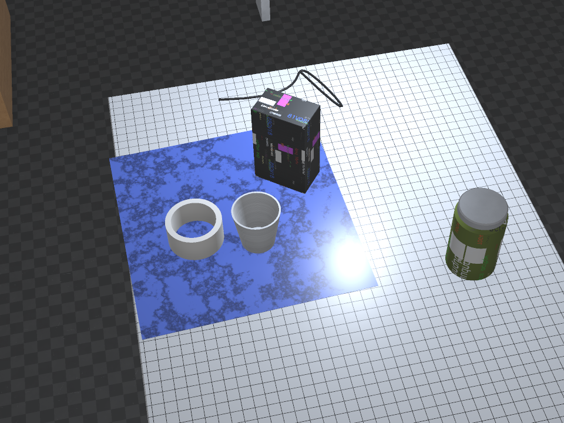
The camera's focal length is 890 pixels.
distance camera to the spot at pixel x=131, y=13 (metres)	3.42
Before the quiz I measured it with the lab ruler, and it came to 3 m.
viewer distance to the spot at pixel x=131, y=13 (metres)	3
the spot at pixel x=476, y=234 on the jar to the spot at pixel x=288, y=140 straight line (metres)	0.31
